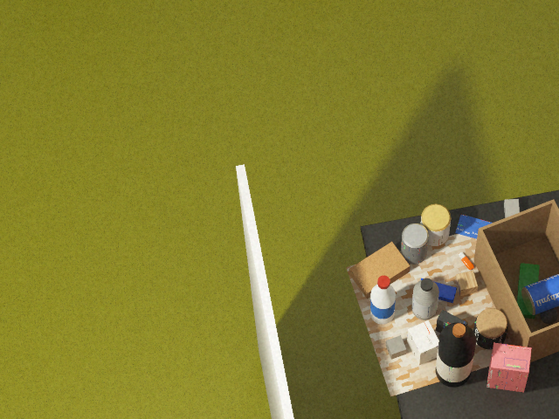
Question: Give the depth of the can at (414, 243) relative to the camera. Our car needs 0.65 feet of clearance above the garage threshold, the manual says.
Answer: 17.3 feet

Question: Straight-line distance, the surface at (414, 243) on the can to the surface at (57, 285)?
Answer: 4.8 feet

